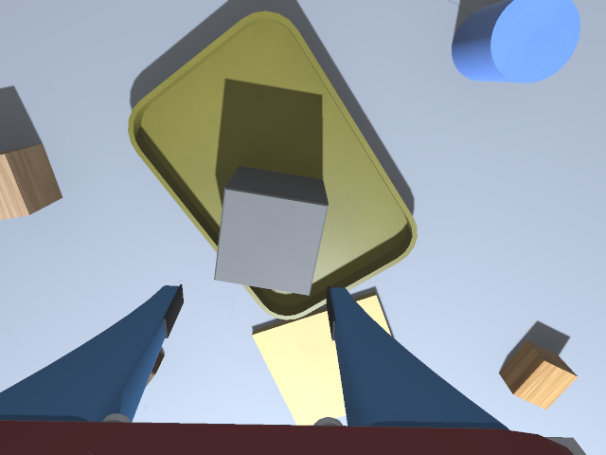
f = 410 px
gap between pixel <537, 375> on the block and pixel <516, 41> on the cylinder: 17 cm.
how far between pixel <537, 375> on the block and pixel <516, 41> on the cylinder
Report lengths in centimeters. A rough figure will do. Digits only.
17
